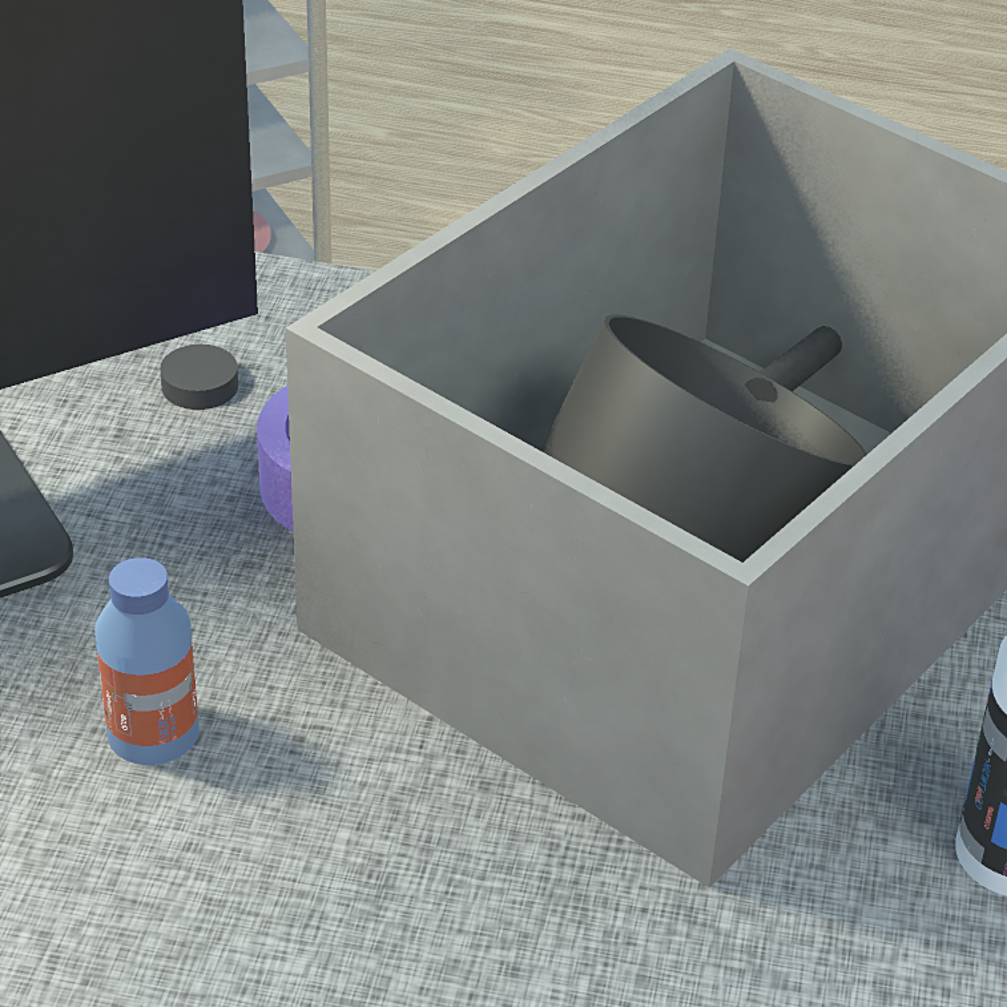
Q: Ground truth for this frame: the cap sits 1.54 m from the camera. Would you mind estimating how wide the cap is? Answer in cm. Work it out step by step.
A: Depth ≈ 154.0 cm (your figure)
Endpoints: (161, 377), (237, 377)
Span in pixels = 237 - 161 = 76 px
Focal length ≈ 2390 px
Physical span = depth × span in pixels / focal length = 154.0 × 76 / 2390 = 4.9 cm
